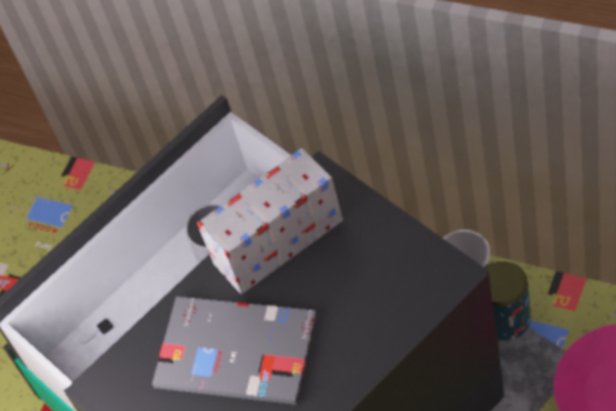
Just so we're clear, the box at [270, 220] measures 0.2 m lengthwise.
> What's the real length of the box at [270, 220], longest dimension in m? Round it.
0.2 m.
